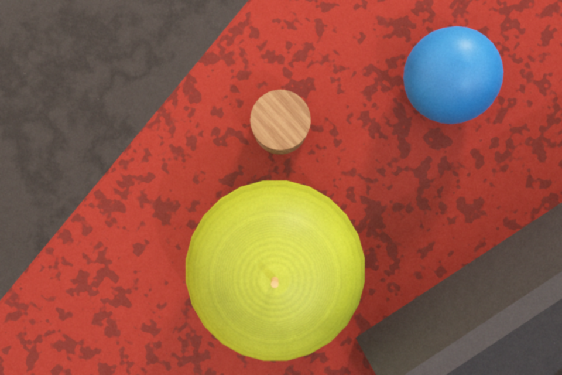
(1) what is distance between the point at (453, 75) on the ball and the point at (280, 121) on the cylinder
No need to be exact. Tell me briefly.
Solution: Straight line: 0.08 m.
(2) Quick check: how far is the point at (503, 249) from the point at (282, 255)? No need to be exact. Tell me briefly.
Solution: I'd say 0.12 m.
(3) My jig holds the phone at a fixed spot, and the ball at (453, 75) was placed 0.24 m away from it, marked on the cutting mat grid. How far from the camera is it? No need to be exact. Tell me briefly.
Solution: You said it's 0.24 m.
